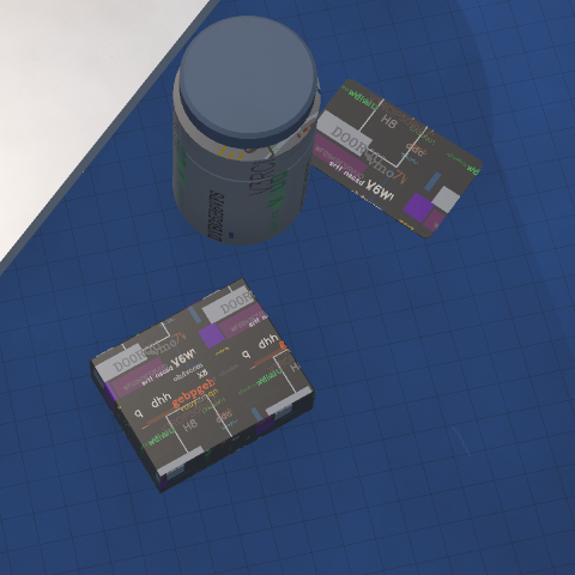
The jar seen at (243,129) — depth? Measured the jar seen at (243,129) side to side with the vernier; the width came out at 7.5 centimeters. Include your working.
Real size ≈ 7.5 cm (your figure)
Opposite edges: (173, 127), (314, 133)
Size in pixels = √((314 - 173)² + (133 - 127)²) = 141 px
Focal length ≈ 2040 px
Depth = focal length · real size / size in pixels = 2040 · 7.5 / 141 = 108.5 cm
